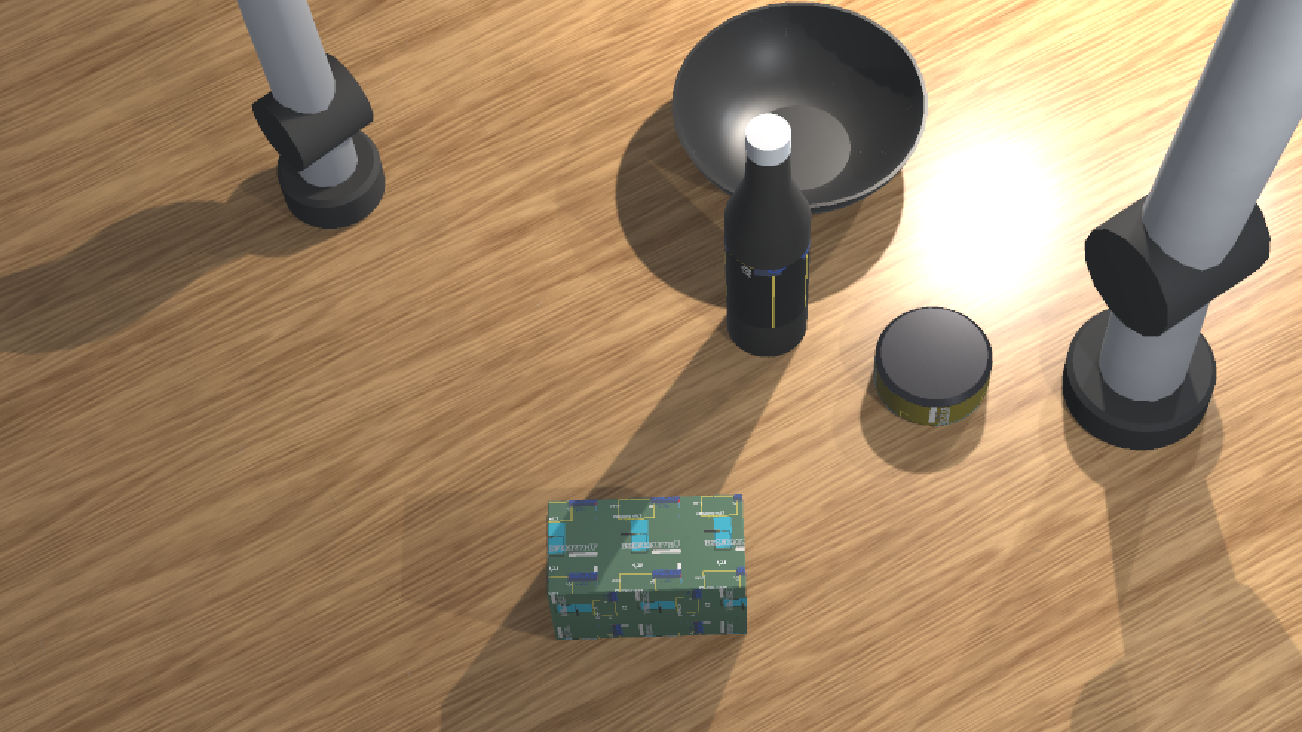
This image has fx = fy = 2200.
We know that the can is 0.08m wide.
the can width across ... 0.08m.
